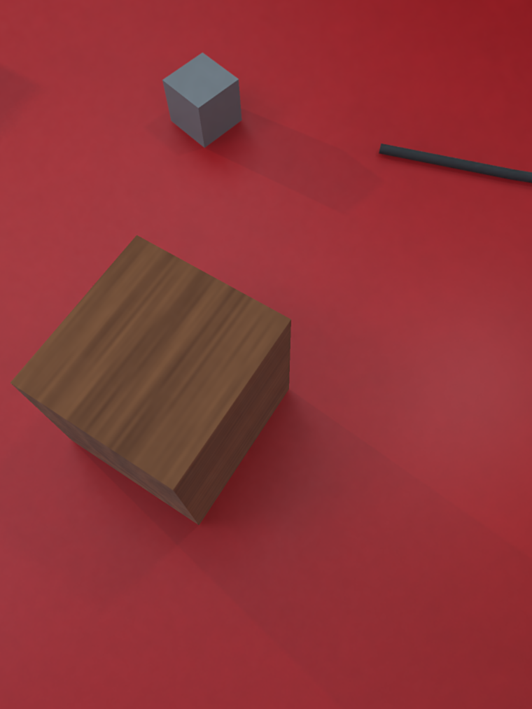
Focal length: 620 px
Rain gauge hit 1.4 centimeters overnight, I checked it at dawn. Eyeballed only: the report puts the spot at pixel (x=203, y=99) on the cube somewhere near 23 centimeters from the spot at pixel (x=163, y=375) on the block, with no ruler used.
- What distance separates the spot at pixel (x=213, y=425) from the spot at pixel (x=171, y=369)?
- about 2.1 centimeters
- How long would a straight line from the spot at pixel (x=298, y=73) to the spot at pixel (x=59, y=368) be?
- about 20.3 centimeters
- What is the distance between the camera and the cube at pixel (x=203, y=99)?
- about 26.6 centimeters
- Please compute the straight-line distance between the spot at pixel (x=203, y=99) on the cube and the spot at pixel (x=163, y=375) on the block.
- about 14.5 centimeters
